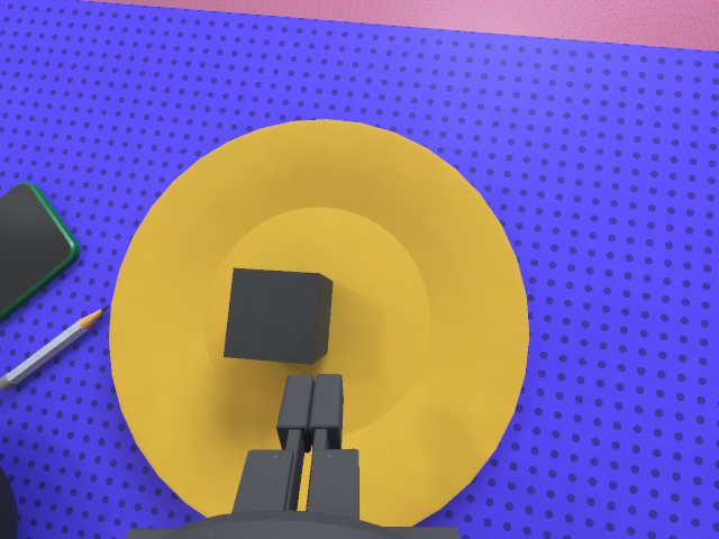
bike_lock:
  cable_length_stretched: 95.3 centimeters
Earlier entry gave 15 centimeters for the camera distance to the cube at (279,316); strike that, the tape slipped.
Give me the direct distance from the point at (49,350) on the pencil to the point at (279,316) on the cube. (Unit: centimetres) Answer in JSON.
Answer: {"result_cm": 18.3}
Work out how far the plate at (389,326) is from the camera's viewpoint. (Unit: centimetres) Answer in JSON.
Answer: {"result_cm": 23.2}
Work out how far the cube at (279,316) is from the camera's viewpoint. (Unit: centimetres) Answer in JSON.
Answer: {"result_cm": 18.9}
